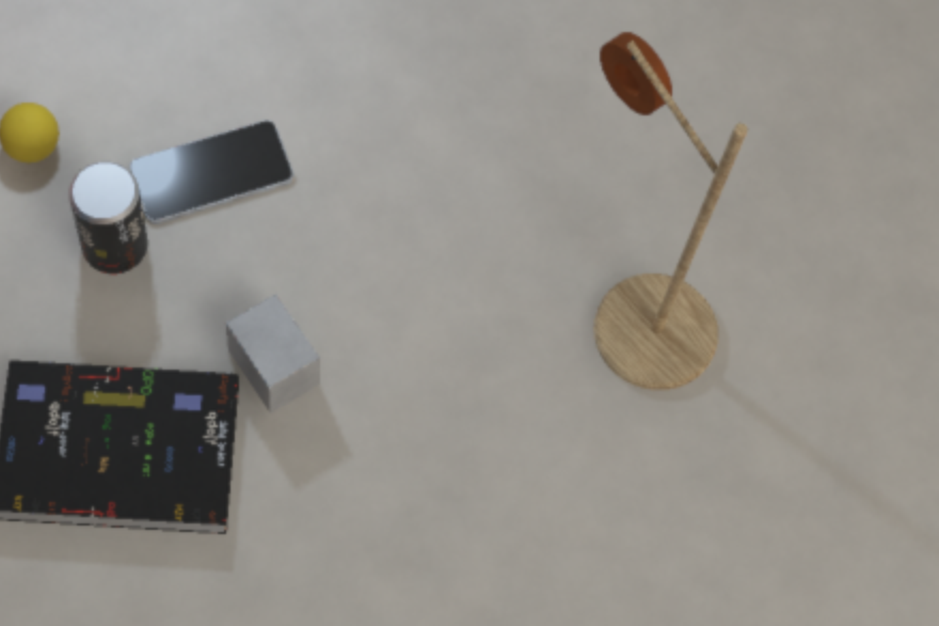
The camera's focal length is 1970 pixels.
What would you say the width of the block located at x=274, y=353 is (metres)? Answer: For the block located at x=274, y=353, the width is 0.07 metres.
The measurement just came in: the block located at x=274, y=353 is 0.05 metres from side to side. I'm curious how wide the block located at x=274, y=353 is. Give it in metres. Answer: Edge to edge, the block located at x=274, y=353 spans 0.05 metres.
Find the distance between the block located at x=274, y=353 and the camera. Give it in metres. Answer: Seen from the camera, the block located at x=274, y=353 lies at a depth of 1.35 metres.
